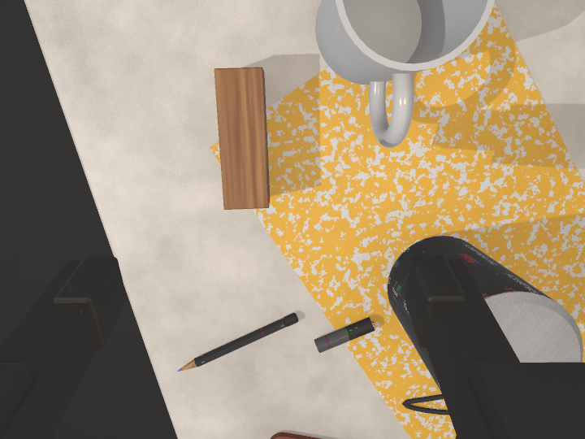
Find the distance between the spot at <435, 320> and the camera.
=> 11.6 centimetres.
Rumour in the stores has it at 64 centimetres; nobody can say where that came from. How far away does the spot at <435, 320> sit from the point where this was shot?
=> 11.6 centimetres.
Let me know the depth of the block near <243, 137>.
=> 25.9 centimetres.
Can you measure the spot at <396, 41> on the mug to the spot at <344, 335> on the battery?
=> 20.2 centimetres.
